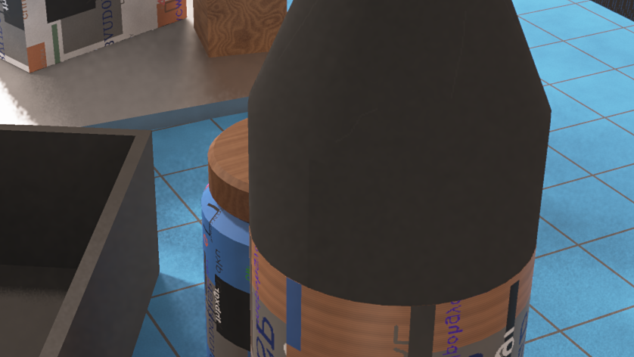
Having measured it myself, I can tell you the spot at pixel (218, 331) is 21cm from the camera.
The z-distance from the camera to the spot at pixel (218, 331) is 21cm.
